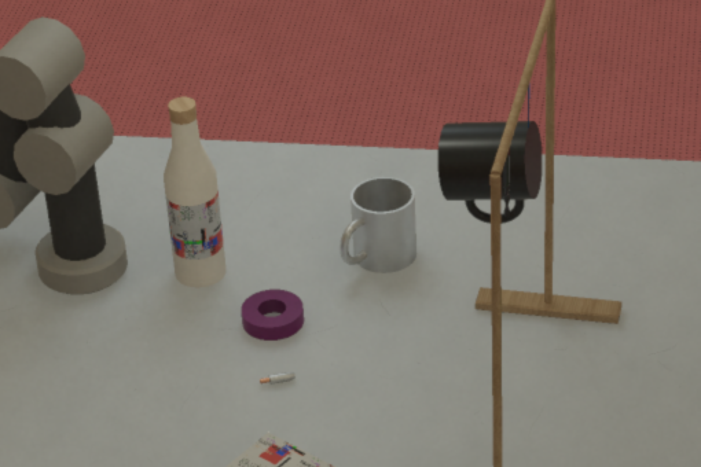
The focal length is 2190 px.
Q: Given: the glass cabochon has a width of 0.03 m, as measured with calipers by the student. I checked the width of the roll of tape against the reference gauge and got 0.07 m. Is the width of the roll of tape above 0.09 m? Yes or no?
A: no
